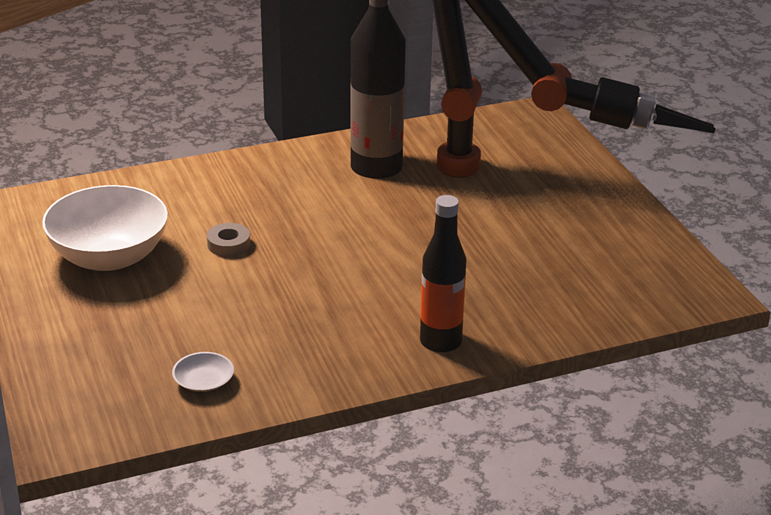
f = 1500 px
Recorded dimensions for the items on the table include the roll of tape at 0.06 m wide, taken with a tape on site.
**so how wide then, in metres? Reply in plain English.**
The span of the roll of tape from edge to edge is 0.06 m.

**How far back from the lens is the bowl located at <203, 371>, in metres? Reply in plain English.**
The distance between the lens and the bowl located at <203, 371> is 1.91 m.

